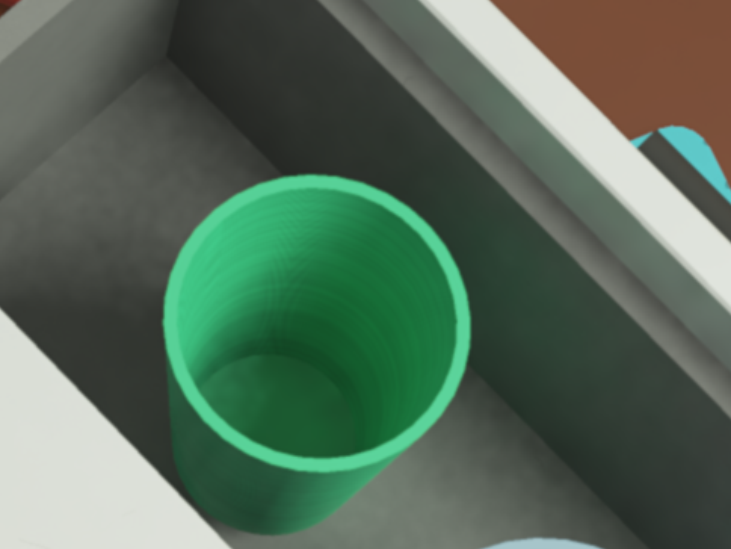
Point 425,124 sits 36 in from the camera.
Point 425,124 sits 36 in from the camera.
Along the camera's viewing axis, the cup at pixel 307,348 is 39 in out.
